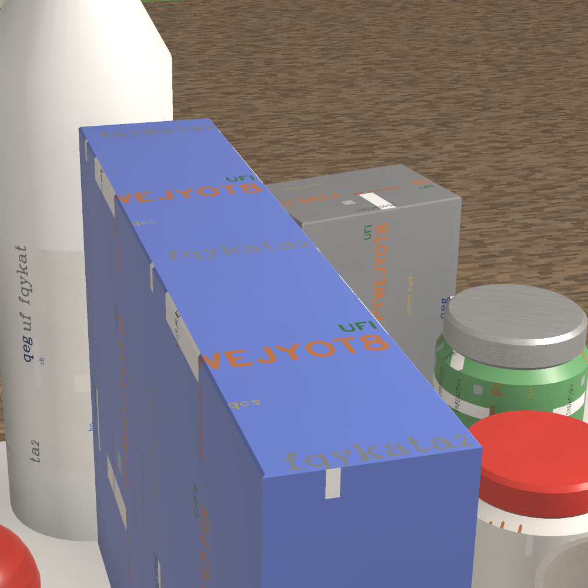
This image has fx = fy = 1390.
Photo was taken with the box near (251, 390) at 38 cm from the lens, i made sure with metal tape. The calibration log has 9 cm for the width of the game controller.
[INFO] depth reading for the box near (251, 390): 38 cm
